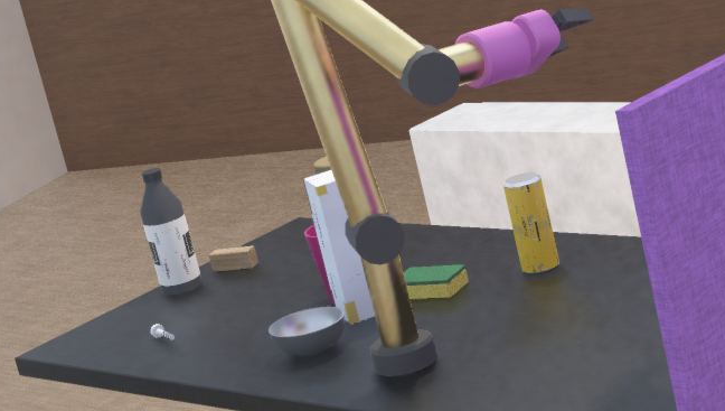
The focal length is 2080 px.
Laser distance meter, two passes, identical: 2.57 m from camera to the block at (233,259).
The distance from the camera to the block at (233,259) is 2.57 m.
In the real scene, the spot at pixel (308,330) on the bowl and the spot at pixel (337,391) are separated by 0.18 m, point to point.
